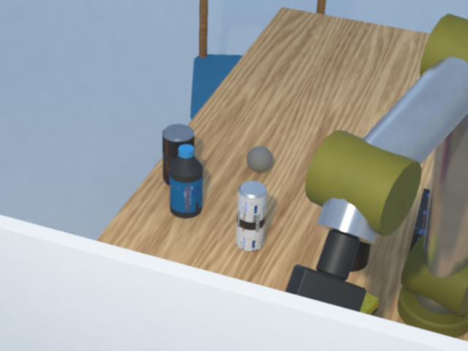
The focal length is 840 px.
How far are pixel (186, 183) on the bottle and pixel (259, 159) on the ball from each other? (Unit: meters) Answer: About 0.22m.
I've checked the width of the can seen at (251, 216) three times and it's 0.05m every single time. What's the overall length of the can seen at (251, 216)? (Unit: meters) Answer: About 0.13m.
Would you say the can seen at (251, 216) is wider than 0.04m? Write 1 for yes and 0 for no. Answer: 1
